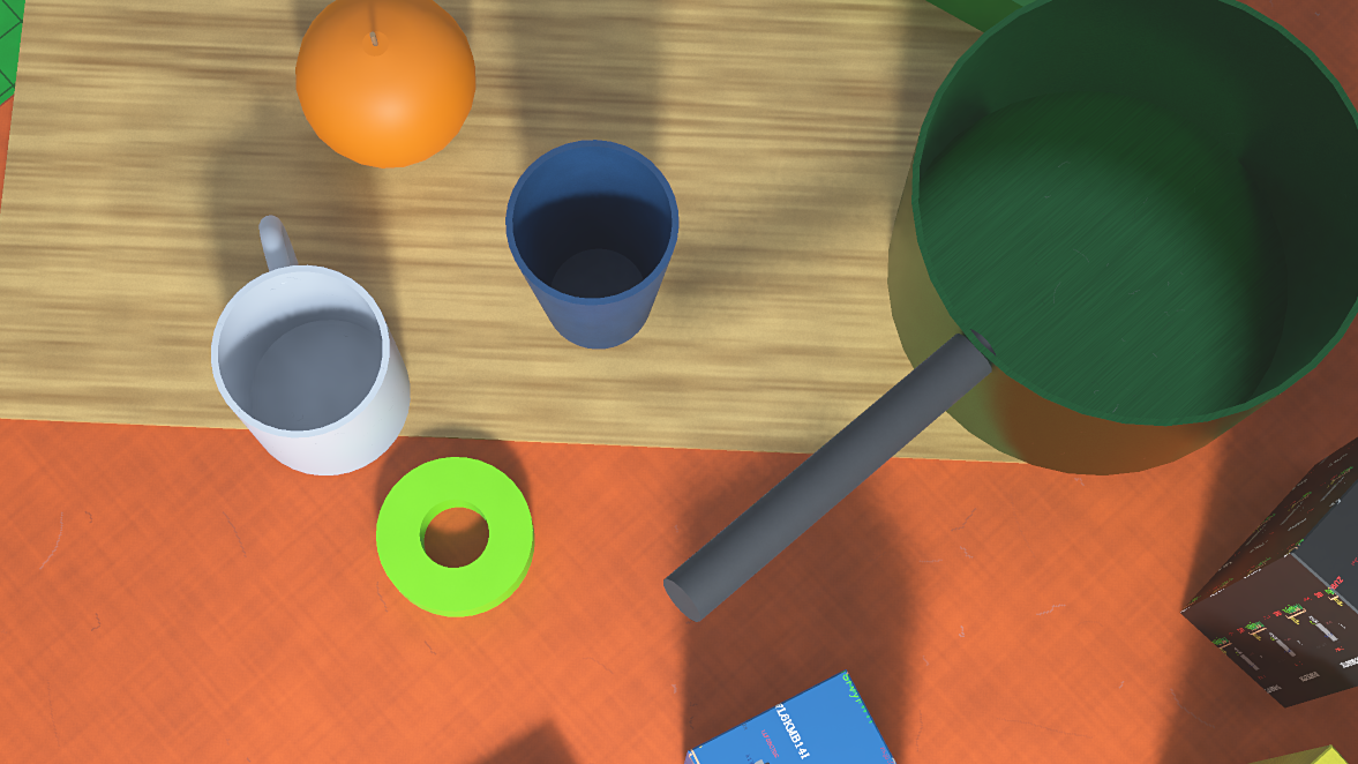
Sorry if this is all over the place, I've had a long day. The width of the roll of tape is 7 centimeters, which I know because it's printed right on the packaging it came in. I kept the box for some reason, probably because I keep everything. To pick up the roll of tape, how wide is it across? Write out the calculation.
Physical size ~ 7.0 cm (given)
Answer: 7.0 cm
